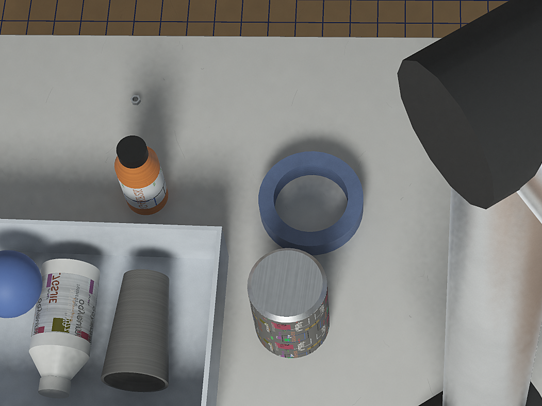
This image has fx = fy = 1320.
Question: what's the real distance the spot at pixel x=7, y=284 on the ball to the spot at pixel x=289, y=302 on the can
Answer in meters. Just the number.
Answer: 0.27

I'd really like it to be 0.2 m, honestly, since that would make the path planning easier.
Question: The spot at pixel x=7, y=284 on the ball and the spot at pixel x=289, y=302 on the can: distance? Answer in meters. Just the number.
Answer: 0.27

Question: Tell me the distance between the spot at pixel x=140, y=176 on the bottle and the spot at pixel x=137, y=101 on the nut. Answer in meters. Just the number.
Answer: 0.15

